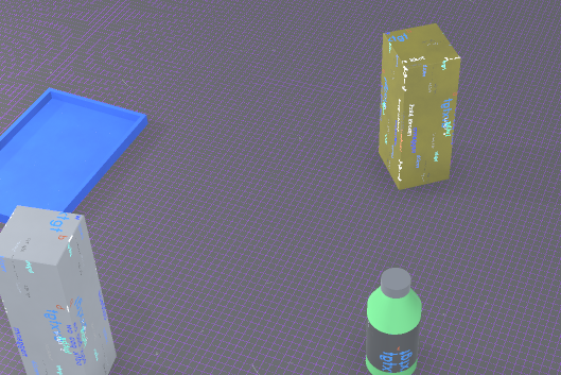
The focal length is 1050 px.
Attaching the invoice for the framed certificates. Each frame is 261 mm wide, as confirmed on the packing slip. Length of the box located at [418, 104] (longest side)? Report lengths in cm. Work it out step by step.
Distance from the camera ≈ 130.1 cm
Endpoints: (416, 184), (422, 25)
Apparent span = √((422 − 416)² + (184 − 25)²) = 159 px
Physical span = distance from the camera × apparent span ÷ focal length = 130.1 × 159 ÷ 1050 = 19.7 cm
